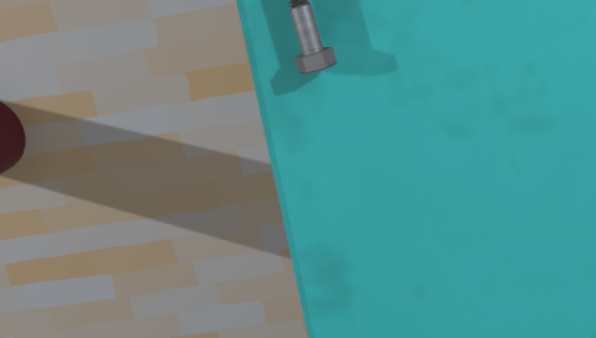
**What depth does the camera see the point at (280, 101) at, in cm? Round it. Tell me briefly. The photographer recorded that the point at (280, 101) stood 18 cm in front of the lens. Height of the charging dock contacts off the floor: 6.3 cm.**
Measured from the camera, the point at (280, 101) is 18 cm away.

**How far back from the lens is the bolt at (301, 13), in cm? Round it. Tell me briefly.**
The camera is separated from the bolt at (301, 13) by 17 cm.

